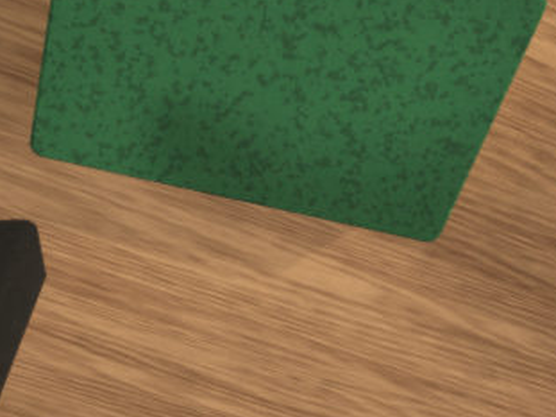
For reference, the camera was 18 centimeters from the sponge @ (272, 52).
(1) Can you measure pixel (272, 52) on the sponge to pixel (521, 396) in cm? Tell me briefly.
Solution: 18 centimeters
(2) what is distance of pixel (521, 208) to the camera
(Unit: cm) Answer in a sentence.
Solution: The depth is 24.1 centimeters.
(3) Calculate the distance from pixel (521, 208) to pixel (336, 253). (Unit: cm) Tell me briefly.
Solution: 6.2 centimeters
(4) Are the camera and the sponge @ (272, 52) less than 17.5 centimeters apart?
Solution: no
